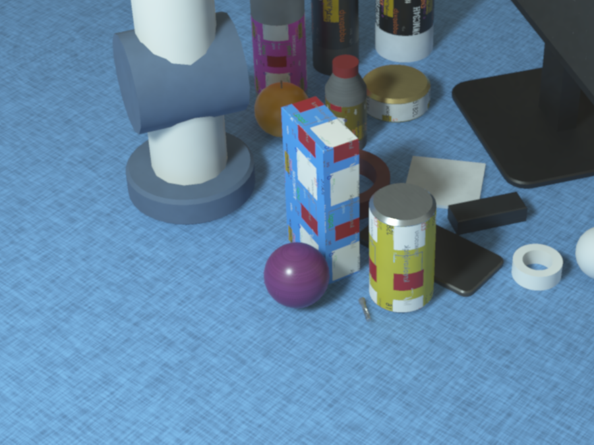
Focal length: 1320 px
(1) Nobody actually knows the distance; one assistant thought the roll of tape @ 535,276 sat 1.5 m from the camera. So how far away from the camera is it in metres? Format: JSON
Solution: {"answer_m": 1.4}
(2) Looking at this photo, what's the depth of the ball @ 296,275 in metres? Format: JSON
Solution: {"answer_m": 1.3}
